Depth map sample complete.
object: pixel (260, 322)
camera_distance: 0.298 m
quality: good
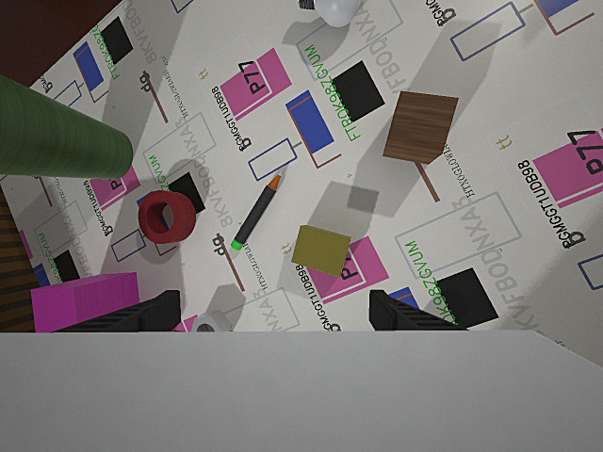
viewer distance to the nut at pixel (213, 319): 0.289 m
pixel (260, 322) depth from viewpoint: 0.298 m
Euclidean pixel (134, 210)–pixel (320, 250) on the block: 0.273 m
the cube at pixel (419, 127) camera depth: 0.205 m
